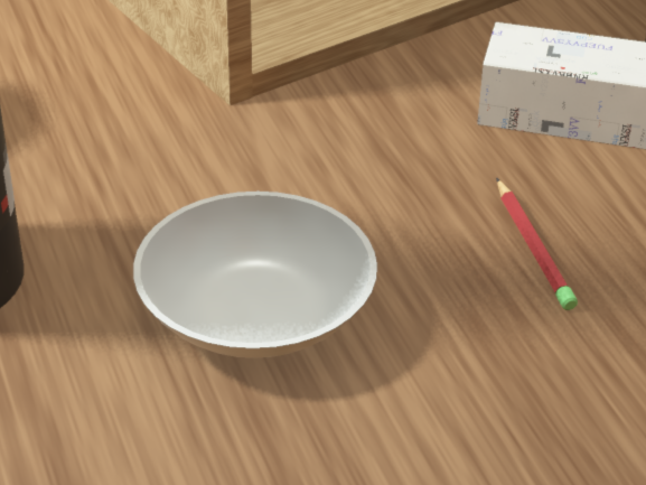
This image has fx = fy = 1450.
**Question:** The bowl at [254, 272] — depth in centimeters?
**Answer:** 67.5

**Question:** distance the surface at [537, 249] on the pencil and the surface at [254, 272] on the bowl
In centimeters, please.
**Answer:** 13.5

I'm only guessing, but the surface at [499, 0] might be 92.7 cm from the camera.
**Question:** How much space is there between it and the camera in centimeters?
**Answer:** 87.5

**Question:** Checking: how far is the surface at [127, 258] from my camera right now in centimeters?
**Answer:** 68.8

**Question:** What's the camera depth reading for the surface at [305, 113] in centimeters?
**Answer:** 78.6

